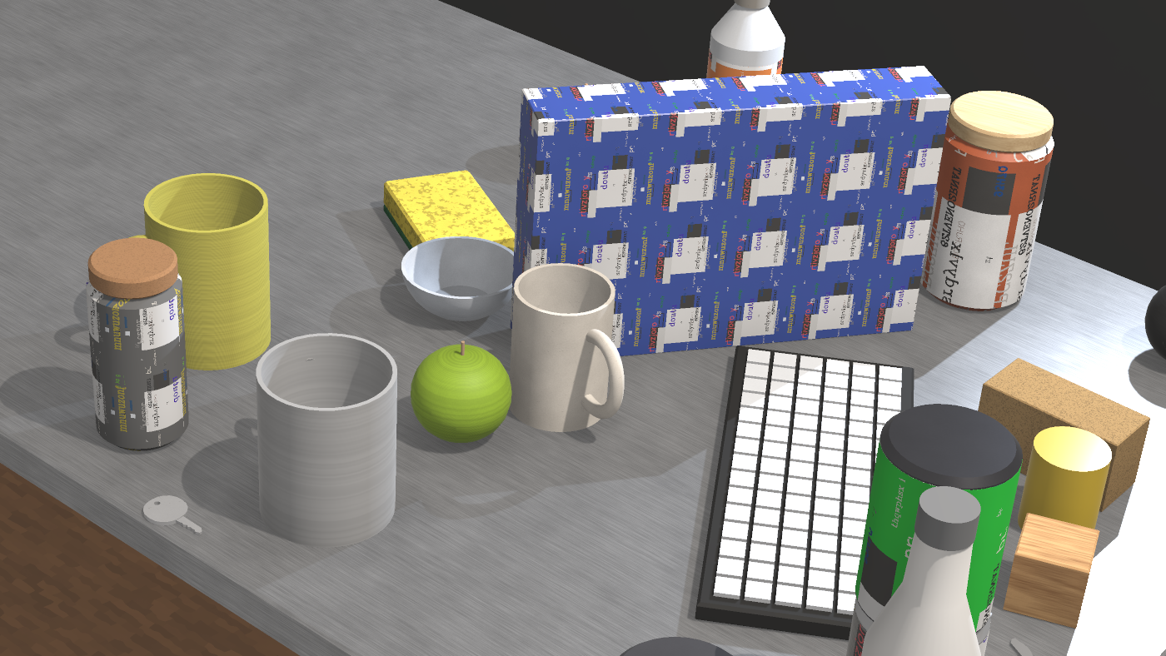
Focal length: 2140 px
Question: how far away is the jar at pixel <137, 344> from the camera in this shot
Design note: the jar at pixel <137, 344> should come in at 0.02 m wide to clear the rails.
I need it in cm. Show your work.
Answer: Actual size: about 6.1 cm
Opposite edges: (90, 347), (184, 341)
Apparent size = sqrt((184 - 90)^2 + (347 - 341)^2) = 94 px
Depth = focal length * actual size / apparent size = 2140 * 6.1 / 94 = 138.9 cm
